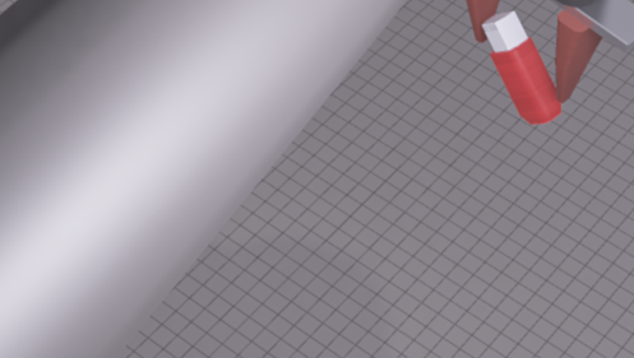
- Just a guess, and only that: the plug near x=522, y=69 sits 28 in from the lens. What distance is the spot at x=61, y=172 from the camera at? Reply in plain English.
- Roughly 10.9 in.
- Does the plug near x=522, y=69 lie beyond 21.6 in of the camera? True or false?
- True
